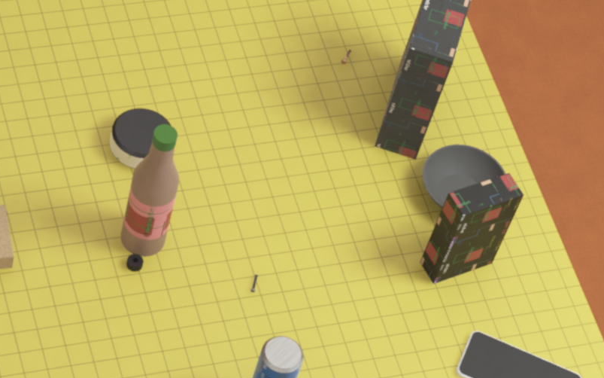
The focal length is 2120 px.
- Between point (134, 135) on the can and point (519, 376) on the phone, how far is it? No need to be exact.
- Around 61 cm.
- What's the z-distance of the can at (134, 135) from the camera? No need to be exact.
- Around 288 cm.
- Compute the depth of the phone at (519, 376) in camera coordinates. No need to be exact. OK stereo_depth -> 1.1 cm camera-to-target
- Roughly 280 cm. The 1.1 cm figure must have the wrong number or unit.
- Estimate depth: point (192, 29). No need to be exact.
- Around 305 cm.
